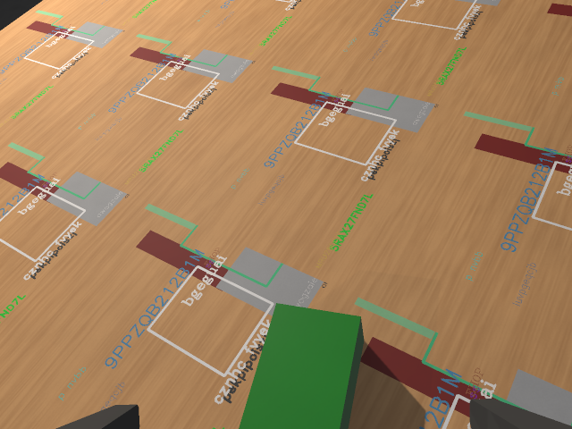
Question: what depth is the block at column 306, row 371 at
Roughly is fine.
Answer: 23 centimeters

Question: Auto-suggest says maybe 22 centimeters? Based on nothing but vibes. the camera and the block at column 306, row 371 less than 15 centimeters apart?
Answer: no

